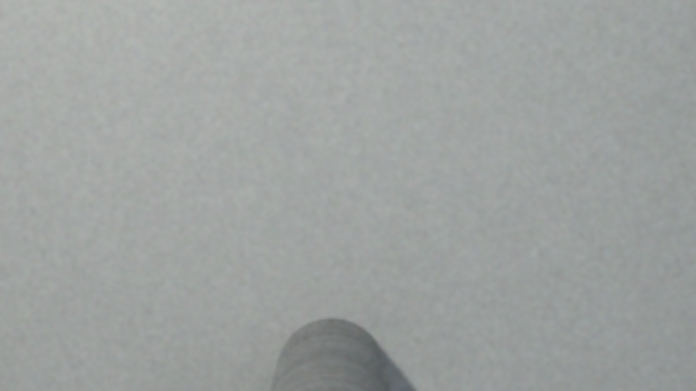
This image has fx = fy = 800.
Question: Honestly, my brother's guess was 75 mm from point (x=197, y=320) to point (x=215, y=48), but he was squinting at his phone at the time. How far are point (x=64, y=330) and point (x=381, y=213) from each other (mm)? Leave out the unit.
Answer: 110

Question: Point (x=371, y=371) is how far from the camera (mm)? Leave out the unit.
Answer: 218

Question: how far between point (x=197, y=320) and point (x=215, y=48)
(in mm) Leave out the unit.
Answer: 88

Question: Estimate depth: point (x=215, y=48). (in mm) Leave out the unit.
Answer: 255

